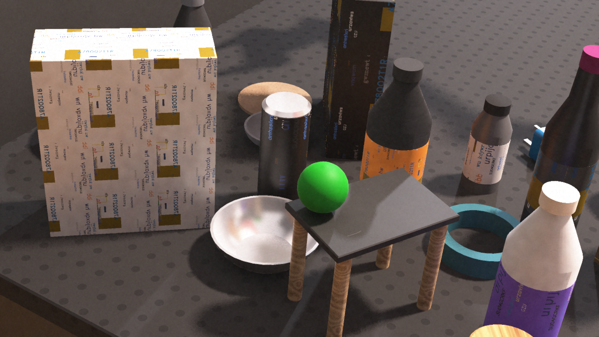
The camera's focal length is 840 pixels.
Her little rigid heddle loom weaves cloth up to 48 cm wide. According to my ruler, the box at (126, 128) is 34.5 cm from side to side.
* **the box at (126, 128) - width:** 34.5 cm.
